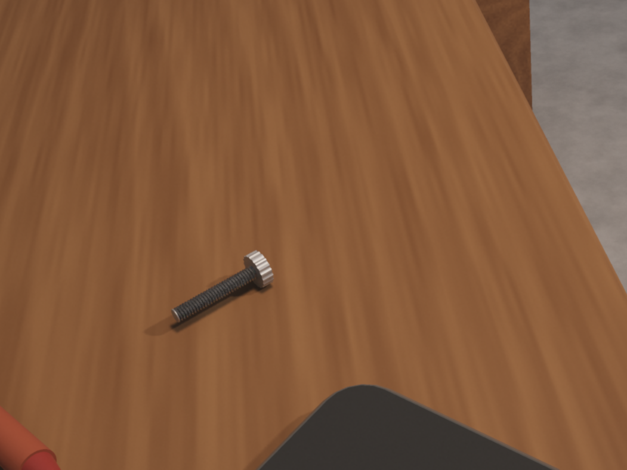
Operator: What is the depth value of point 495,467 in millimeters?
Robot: around 200 mm
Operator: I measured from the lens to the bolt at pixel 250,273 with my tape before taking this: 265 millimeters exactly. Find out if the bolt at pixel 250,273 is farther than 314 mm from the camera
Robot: nope
